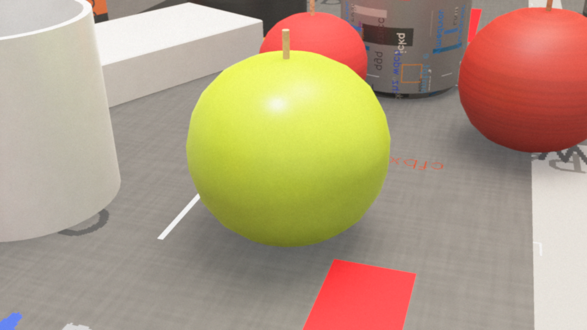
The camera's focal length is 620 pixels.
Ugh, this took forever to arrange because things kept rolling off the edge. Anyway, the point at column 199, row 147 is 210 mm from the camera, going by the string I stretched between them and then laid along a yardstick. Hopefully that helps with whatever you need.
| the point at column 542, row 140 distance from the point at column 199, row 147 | 156 mm |
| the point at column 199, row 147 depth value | 210 mm |
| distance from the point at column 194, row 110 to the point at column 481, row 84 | 132 mm |
